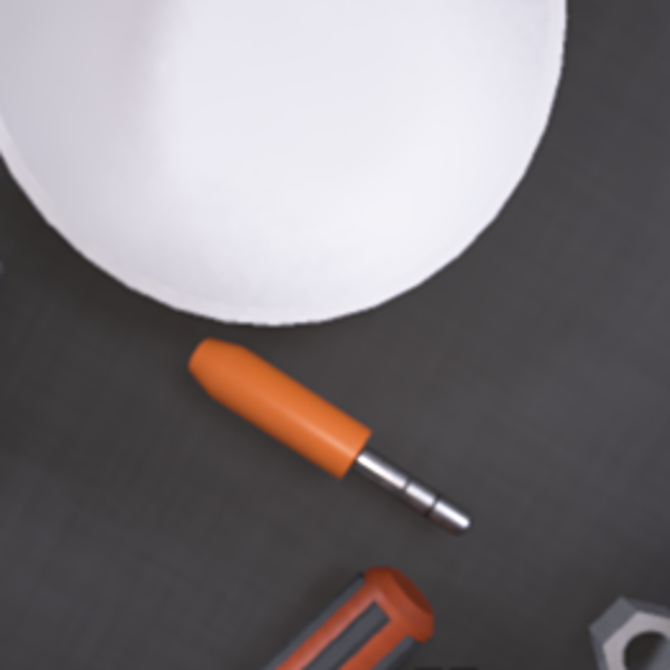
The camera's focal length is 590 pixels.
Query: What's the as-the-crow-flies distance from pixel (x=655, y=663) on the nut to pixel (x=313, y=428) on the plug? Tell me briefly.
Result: Looks like 9.9cm.
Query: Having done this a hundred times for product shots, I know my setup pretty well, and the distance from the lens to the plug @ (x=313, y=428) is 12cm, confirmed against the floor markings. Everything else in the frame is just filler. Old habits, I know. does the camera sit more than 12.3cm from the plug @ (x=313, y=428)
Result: No.
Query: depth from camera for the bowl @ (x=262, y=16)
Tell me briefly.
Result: That's 13.8cm.
